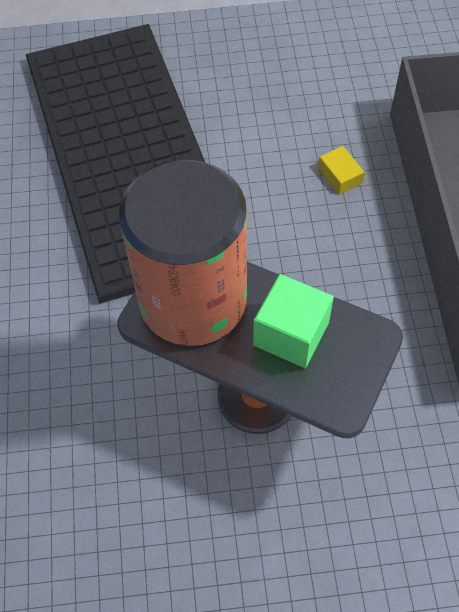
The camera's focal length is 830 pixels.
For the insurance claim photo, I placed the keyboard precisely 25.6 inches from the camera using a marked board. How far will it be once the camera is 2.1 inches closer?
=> 23.5 inches
